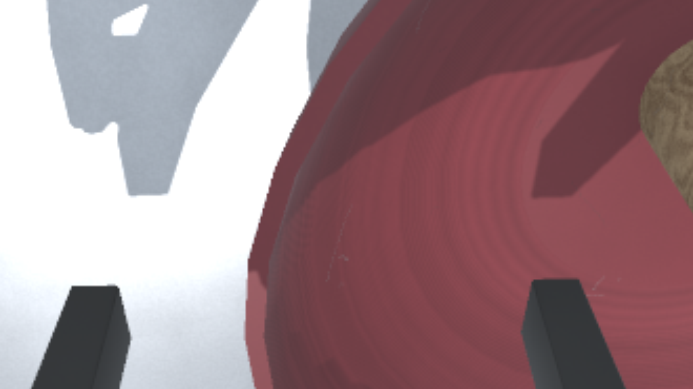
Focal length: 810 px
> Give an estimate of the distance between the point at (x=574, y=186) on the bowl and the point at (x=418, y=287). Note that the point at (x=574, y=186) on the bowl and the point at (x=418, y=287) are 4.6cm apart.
4.6cm
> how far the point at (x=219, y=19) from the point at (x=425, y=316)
9cm
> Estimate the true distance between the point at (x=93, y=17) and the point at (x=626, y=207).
13.6cm
